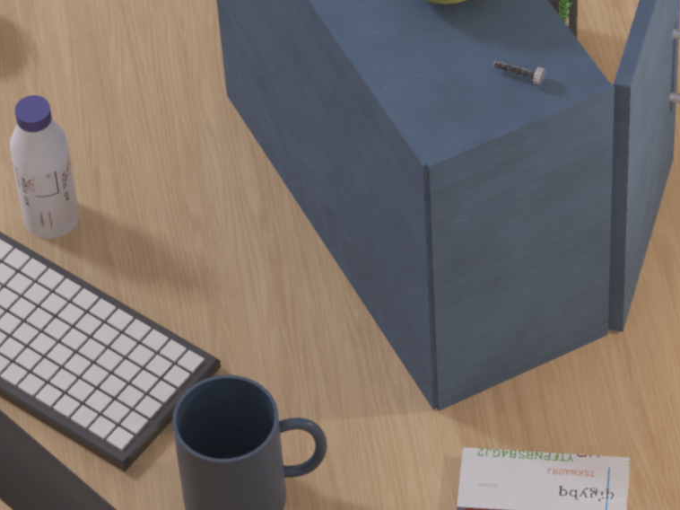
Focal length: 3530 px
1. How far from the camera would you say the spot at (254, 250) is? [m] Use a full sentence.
The range from the camera to the spot at (254, 250) is 3.05 m.
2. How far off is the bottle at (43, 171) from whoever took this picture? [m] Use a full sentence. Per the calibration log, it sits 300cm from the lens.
Seen from the camera, the bottle at (43, 171) lies at a depth of 3 m.
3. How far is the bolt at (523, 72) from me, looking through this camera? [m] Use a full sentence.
Measured from the camera, the bolt at (523, 72) is 2.73 m away.
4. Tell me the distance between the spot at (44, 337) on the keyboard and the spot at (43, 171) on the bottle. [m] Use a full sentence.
The vector from the spot at (44, 337) on the keyboard to the spot at (43, 171) on the bottle has a length of 0.14 m.
